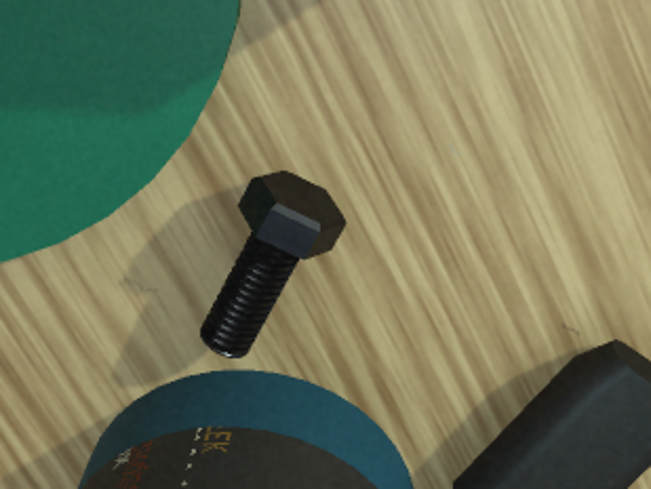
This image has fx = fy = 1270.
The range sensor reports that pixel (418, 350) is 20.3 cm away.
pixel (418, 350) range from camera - 20.3 cm
